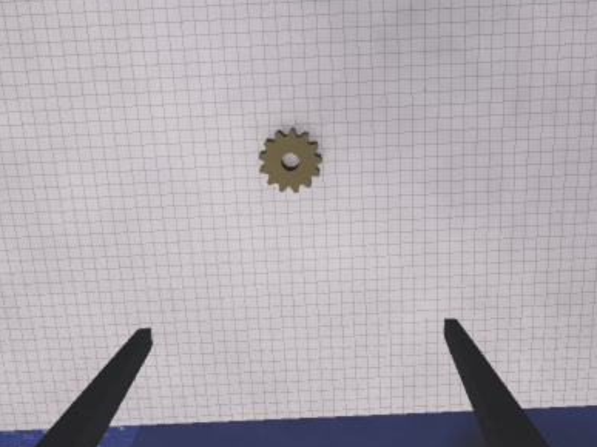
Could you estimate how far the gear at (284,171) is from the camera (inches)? roughly 15.8 inches
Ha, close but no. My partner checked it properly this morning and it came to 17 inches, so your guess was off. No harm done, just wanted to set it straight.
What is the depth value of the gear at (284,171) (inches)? 17 inches
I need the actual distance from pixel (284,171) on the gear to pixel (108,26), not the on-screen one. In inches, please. roughly 6.4 inches
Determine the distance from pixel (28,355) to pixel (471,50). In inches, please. roughly 16.6 inches
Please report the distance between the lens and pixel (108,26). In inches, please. roughly 16.8 inches
